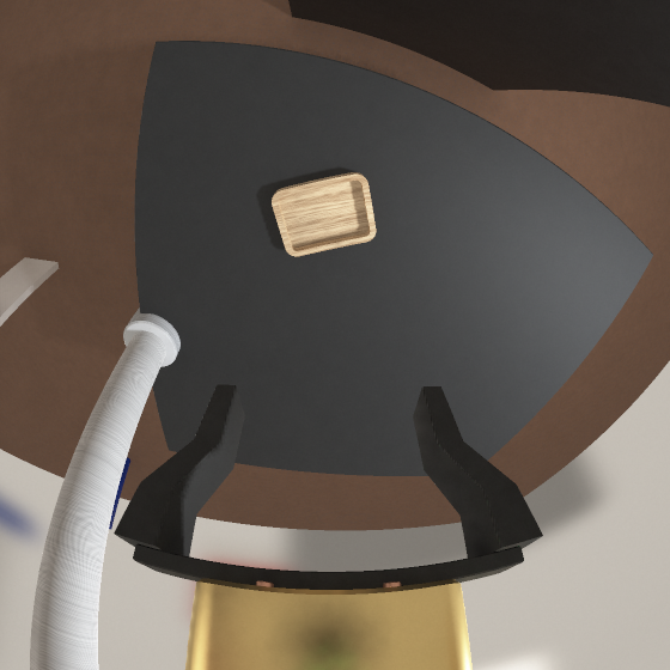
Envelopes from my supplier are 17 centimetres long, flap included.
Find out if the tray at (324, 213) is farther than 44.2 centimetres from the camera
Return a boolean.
false

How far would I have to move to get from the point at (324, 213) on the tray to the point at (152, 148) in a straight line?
about 20.9 centimetres

